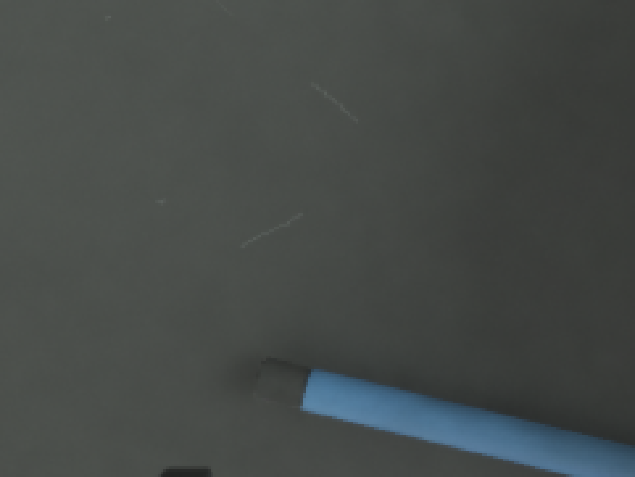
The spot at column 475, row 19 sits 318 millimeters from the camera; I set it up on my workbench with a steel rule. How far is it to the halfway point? 159 millimeters.
